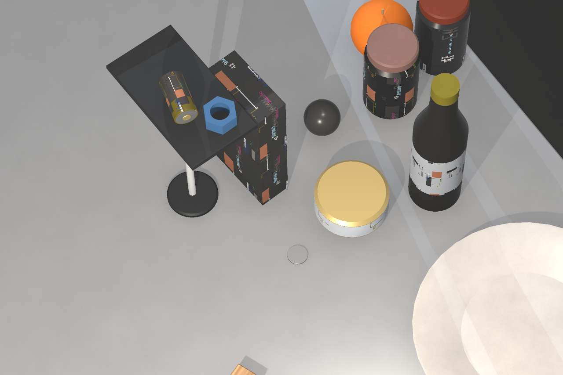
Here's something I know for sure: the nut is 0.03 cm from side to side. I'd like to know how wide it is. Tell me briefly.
0.03 cm can't be right. It looks like about 0.03 m.
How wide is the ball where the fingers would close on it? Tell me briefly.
0.04 m wide.
